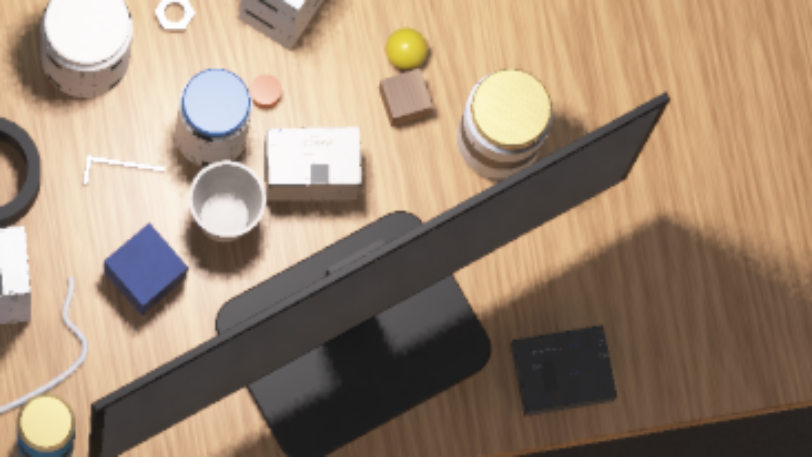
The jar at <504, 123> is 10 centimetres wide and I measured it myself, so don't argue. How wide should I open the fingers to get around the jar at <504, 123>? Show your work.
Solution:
Physical size = 10.0 cm, as given
Answer: 10.0 cm
